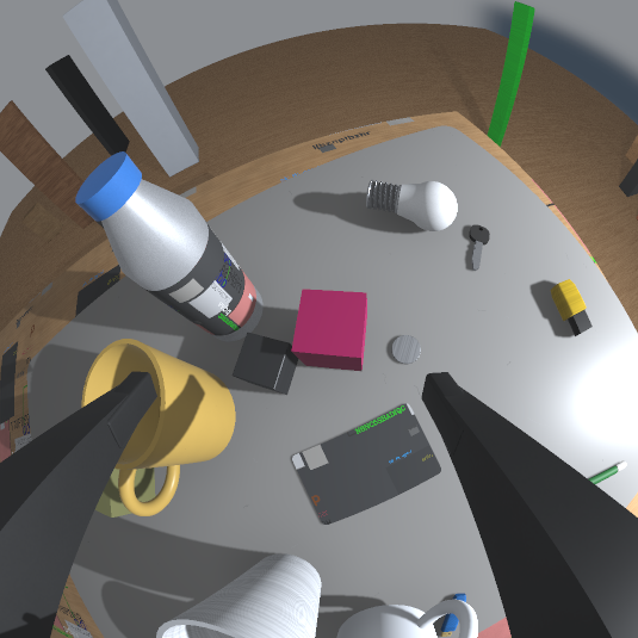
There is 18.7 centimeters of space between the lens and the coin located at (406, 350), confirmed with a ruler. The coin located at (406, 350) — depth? You said it's 18.7 centimeters.
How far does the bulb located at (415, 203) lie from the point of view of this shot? 19.5 centimeters from the camera.
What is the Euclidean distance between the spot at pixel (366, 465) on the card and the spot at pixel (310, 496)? I get 4.3 centimeters.
